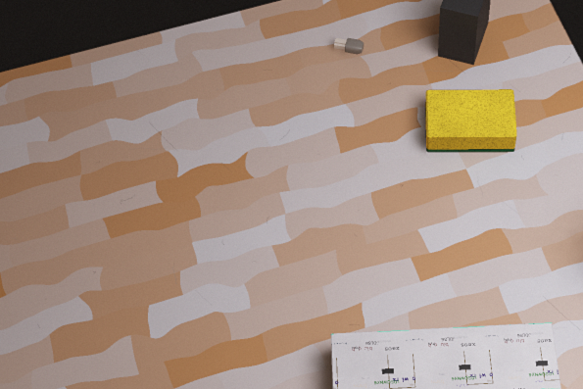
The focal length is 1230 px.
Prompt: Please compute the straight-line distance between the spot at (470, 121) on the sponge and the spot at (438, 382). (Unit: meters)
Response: 0.34

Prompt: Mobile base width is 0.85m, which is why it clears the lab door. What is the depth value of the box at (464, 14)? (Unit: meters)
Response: 1.46

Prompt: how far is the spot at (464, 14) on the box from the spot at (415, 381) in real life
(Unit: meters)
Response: 0.46

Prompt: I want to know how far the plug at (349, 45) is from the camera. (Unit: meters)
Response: 1.56

